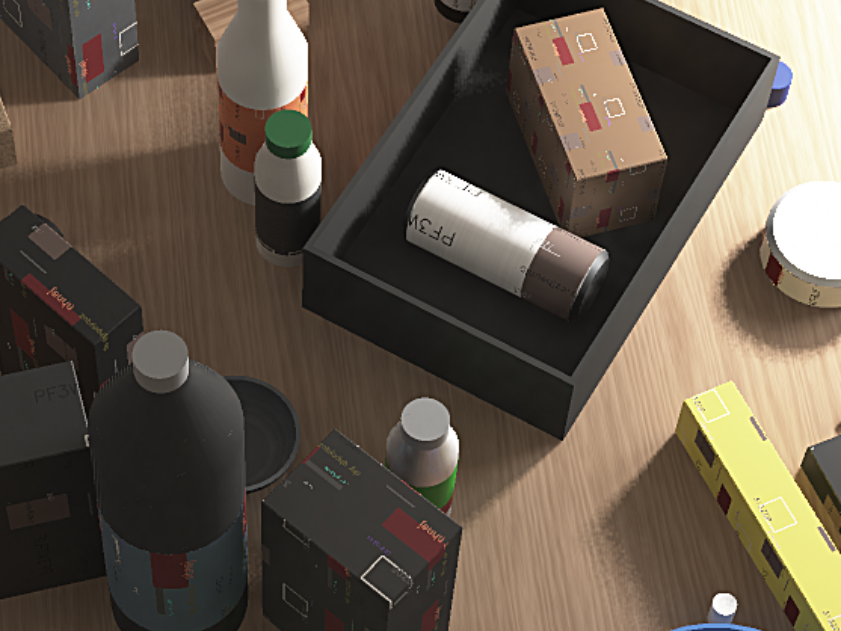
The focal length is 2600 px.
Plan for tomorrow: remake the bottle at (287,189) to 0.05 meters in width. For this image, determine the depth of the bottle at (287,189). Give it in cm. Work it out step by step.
Actual span ~ 4.3 cm
Edge pixels: (255, 187), (320, 187)
Apparent span = 320 - 255 = 65 px
Depth = focal length * actual span / apparent span = 2600 * 4.3 / 65 = 172.0 cm
